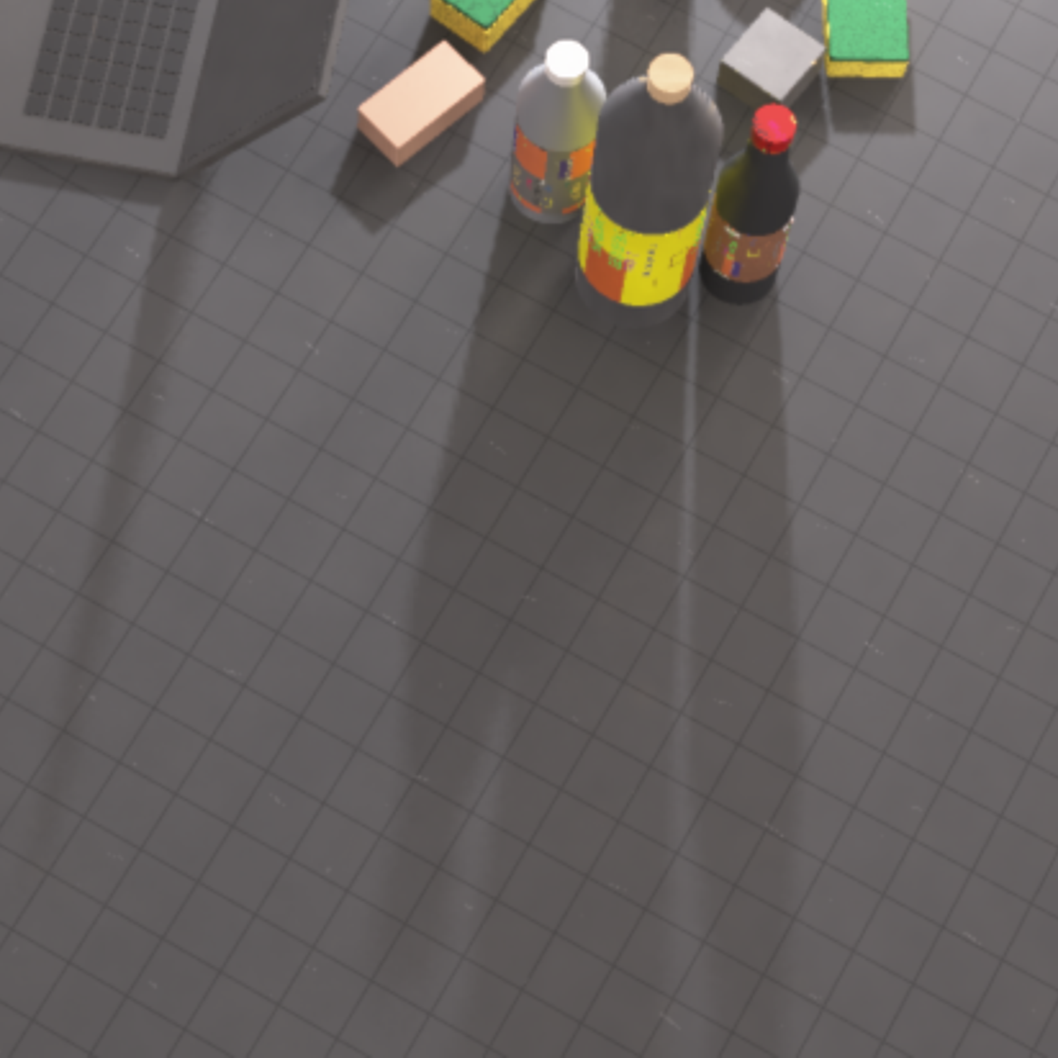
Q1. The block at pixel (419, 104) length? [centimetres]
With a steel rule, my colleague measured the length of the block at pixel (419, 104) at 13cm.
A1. 13cm.

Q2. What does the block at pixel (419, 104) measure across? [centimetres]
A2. 7cm wide.

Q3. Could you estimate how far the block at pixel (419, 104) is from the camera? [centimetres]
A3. It's 340cm away.

